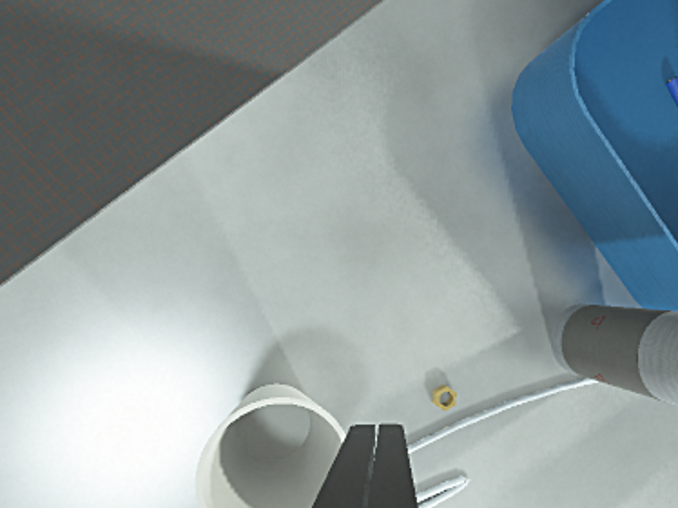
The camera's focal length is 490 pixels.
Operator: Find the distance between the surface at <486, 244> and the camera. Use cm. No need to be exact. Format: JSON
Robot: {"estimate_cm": 37}
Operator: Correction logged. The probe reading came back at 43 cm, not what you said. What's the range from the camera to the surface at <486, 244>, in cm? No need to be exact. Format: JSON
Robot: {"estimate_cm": 43}
